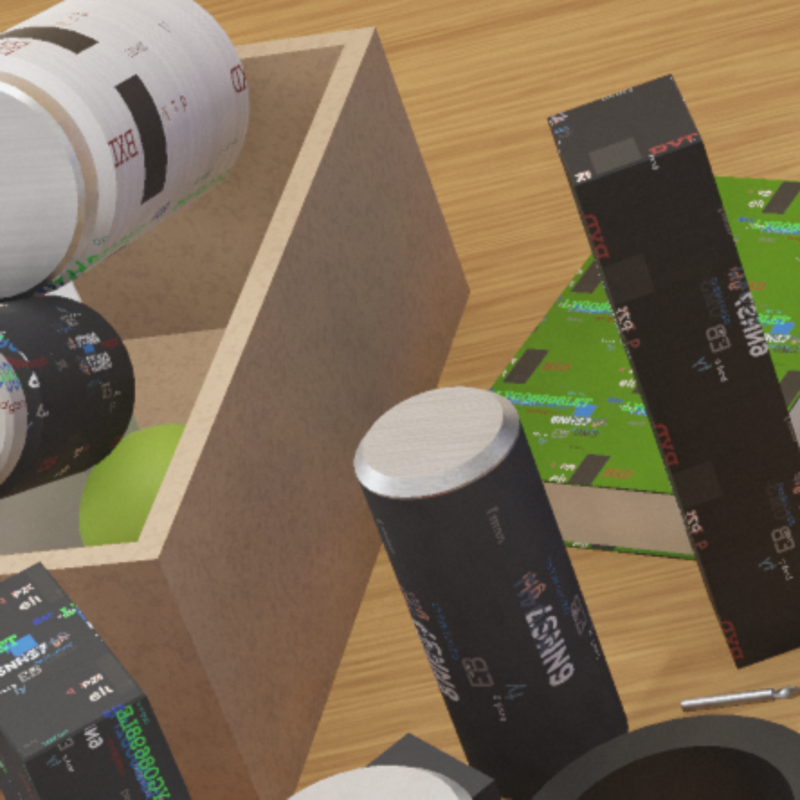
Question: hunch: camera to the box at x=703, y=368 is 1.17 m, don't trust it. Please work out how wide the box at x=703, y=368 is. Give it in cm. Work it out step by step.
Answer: Depth ≈ 139.6 cm
Edges: (640, 393), (768, 350)
Size in pixels = √((768 − 640)² + (393 − 350)²) = 135 px
Focal length ≈ 4490 px
True size = depth × size in pixels / focal length = 139.6 × 135 / 4490 = 4.2 cm
